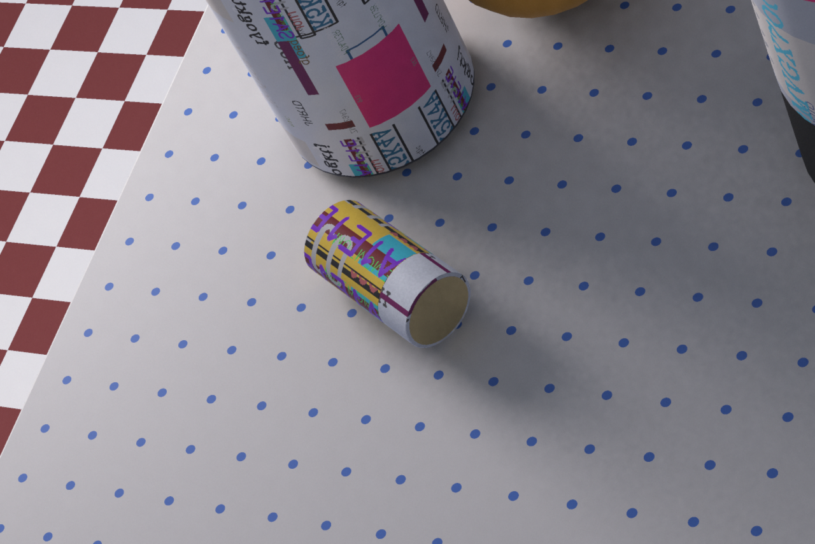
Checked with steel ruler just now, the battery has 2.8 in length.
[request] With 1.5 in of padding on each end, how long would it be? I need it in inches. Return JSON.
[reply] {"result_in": 5.8}
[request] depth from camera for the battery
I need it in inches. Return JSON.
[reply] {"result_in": 34.8}
